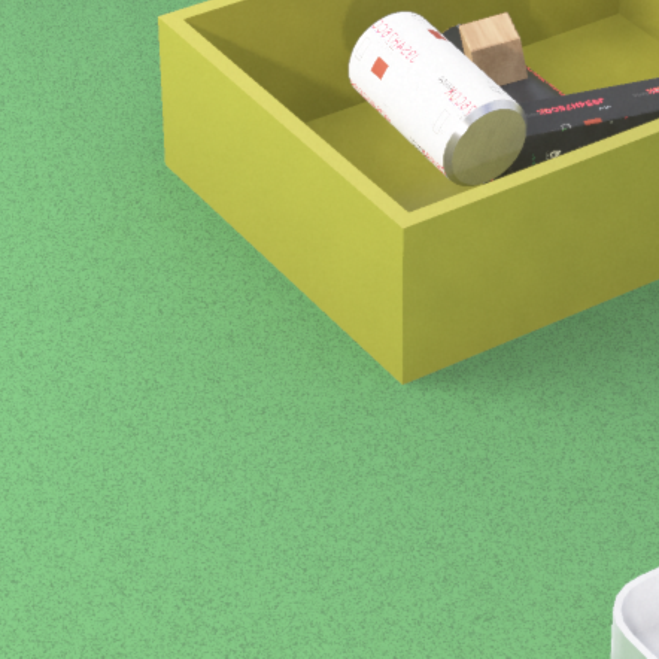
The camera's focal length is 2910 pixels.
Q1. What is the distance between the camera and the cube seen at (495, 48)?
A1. Around 2.02 m.

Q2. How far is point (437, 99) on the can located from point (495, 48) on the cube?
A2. Around 0.15 m.

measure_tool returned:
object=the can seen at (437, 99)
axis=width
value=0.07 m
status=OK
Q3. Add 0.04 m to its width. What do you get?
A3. 0.11 m.

